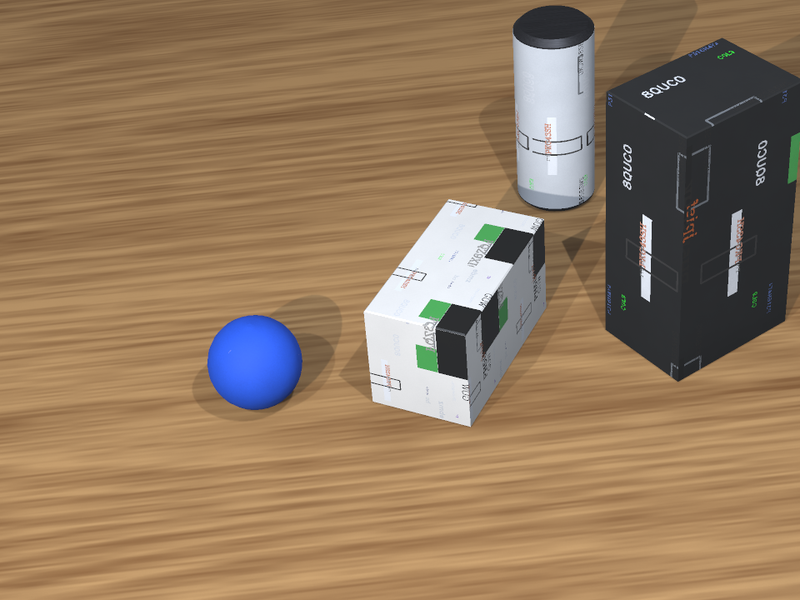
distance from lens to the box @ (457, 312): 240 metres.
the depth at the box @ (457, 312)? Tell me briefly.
About 1.029 metres, going by the photo. Is 240 metres a typo?
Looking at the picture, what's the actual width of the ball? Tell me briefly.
Probably around 0.056 metres.
